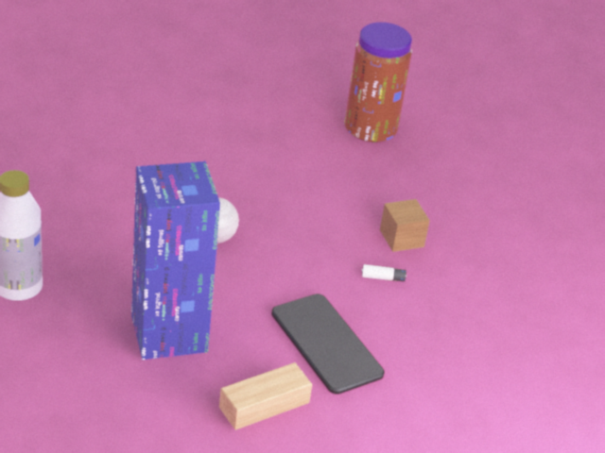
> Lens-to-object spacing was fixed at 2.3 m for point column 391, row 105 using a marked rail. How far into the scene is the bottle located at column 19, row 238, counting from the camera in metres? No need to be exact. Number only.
1.9
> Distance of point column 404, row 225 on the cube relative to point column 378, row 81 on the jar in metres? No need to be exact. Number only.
0.3
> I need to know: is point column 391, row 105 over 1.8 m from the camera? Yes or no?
yes
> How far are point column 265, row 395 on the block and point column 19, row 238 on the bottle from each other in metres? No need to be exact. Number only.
0.4
